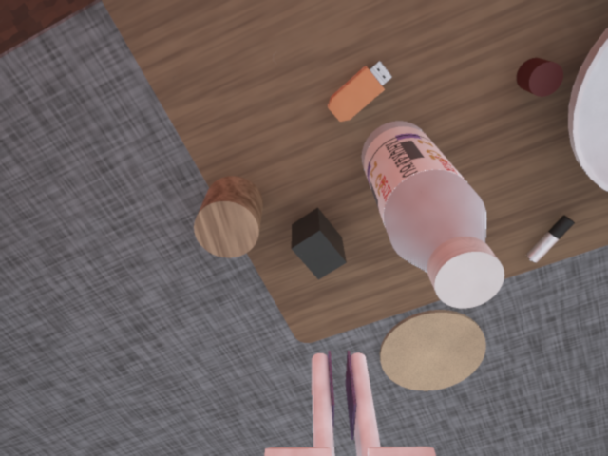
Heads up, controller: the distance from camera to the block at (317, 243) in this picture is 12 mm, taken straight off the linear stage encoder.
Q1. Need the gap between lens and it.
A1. It looks closer to 330 mm, so I'd double-check that 12 mm.

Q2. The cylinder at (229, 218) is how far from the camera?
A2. 311 mm

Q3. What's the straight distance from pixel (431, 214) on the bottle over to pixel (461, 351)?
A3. 267 mm

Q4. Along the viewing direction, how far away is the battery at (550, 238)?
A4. 365 mm

